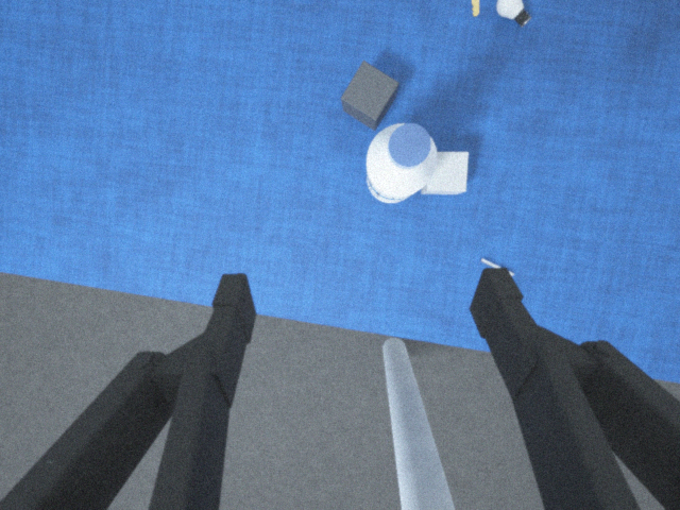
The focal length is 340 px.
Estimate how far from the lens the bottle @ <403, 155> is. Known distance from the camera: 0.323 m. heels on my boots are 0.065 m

0.323 m.

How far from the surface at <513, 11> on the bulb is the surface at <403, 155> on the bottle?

0.376 m.

